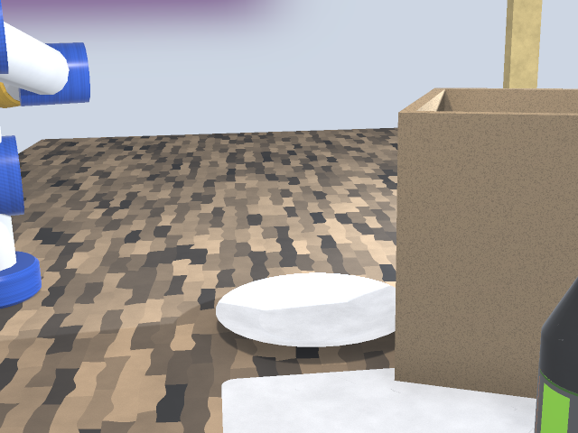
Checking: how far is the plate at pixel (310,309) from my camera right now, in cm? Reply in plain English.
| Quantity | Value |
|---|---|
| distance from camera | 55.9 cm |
Depth: 55.9 cm.
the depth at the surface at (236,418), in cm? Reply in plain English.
Depth: 41.5 cm.
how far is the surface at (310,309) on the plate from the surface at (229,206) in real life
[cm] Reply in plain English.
It comes to 35 cm.
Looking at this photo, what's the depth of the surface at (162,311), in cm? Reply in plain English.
Depth: 57 cm.
